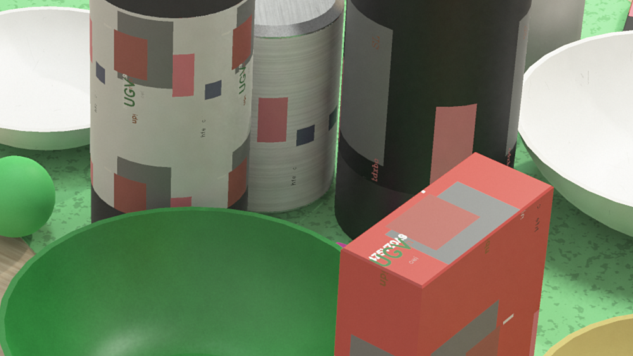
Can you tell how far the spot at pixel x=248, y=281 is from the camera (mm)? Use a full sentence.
Seen from the camera, the spot at pixel x=248, y=281 lies at a depth of 1148 mm.
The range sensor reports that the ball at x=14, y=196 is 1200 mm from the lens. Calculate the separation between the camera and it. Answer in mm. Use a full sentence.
The depth at the ball at x=14, y=196 is 1200 mm.
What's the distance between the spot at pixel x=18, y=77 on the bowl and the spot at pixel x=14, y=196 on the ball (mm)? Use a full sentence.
The straight-line distance between the spot at pixel x=18, y=77 on the bowl and the spot at pixel x=14, y=196 on the ball is 157 mm.
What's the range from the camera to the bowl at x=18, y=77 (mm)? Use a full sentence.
The camera is separated from the bowl at x=18, y=77 by 1342 mm.
